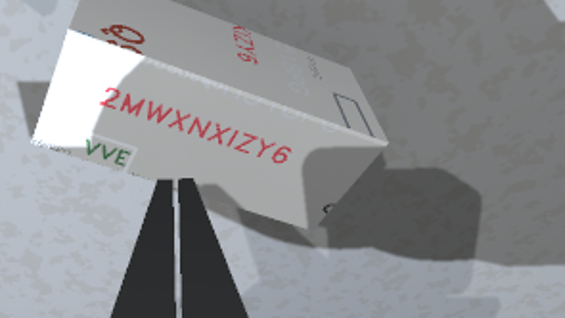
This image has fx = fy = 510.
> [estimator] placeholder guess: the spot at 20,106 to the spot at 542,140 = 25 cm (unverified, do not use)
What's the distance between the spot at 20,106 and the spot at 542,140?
About 16.5 cm
